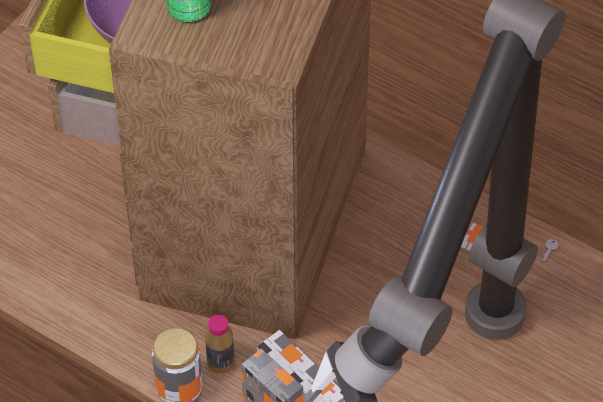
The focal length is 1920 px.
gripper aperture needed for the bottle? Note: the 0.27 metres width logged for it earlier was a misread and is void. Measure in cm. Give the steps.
Distance ≈ 291.9 cm
Opposite edges: (206, 344), (233, 343)
Span in pixels = √((233 - 206)² + (344 - 343)²) = 27 px
Physical span = distance · span in pixels / focal length = 291.9 · 27 / 1920 = 4.1 cm
